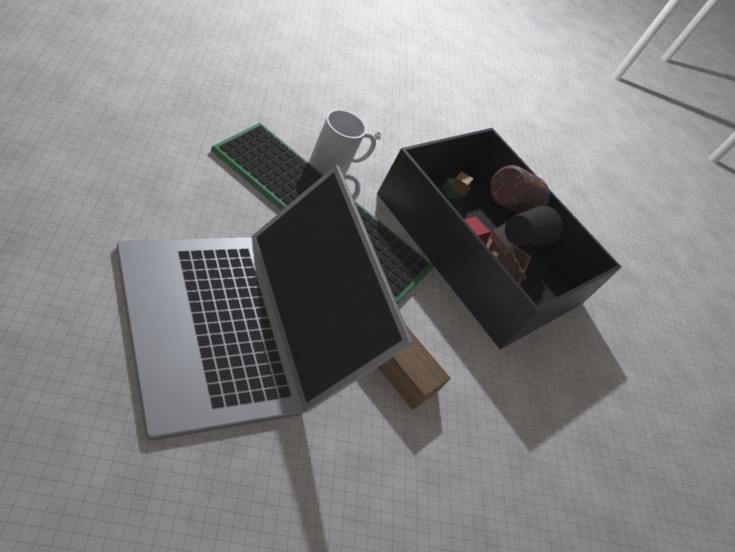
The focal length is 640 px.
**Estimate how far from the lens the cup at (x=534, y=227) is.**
1.094 m

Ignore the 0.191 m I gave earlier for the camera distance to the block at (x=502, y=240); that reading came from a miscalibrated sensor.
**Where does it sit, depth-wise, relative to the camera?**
1.17 m

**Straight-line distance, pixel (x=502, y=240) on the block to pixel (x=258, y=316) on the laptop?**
0.48 m

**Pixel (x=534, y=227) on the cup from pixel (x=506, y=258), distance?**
0.169 m

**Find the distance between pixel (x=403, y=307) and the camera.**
1.088 m

